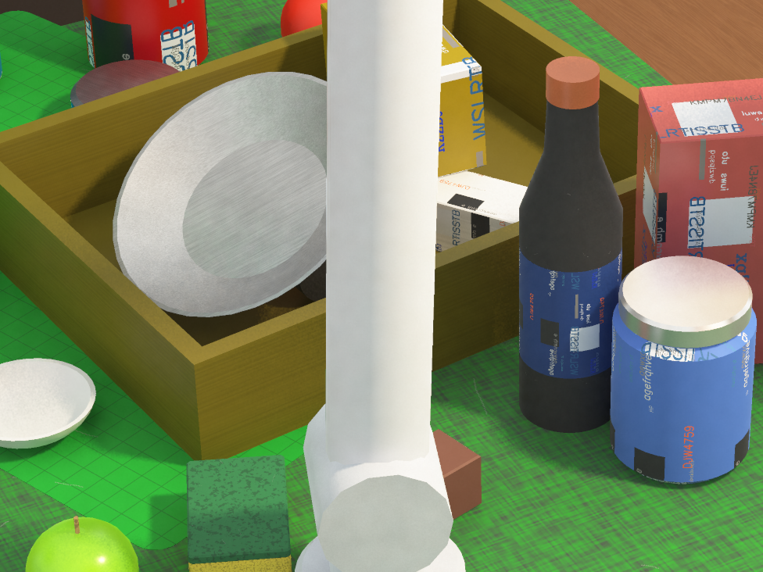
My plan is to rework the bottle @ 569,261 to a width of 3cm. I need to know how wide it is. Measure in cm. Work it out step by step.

Distance from the camera ≈ 150.8 cm
Endpoints: (519, 244), (621, 244)
Size in the image = 621 - 519 = 102 px
Focal length ≈ 2630 px
Actual size = distance from the camera * size in the image / focal length = 150.8 * 102 / 2630 = 5.8 cm
